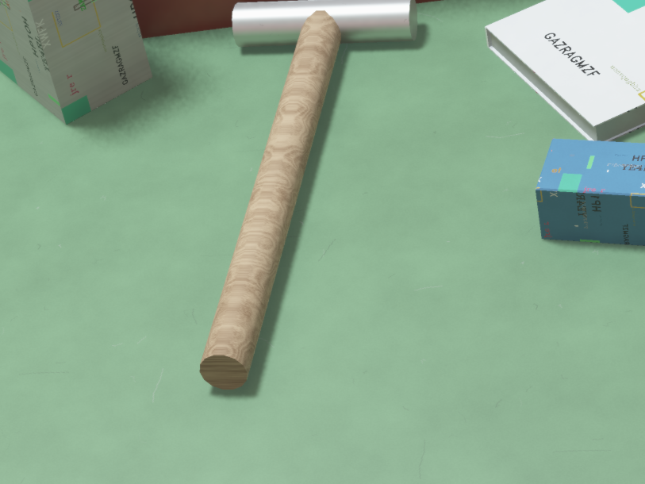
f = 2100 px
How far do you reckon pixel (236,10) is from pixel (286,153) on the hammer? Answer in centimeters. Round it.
15 cm.
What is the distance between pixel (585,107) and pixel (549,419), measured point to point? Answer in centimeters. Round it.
23 cm.
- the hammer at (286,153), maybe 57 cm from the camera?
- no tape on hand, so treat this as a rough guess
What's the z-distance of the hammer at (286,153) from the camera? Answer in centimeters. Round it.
117 cm.
